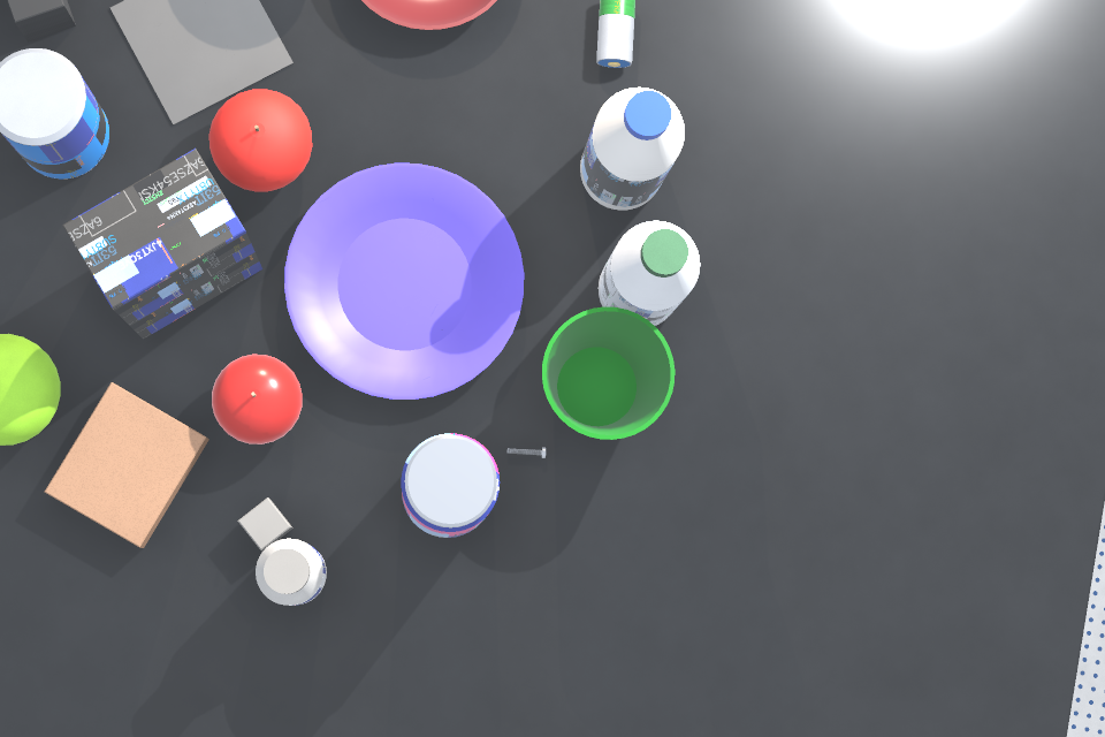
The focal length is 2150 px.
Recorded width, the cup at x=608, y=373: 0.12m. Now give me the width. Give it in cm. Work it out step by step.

True size = 12.0 cm (from the question)
So the width is 12.0 cm.
